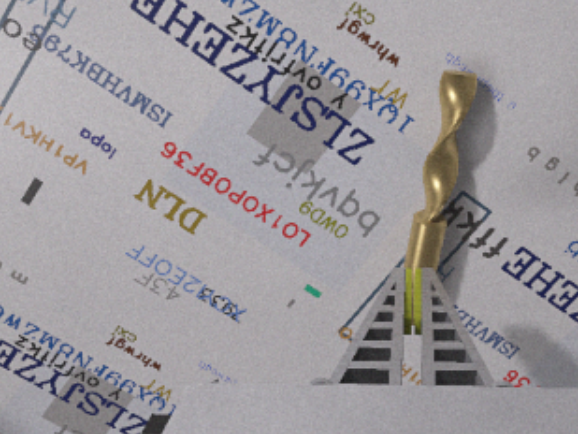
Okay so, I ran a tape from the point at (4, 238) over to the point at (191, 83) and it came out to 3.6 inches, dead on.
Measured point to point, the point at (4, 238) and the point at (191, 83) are 3.6 inches apart.
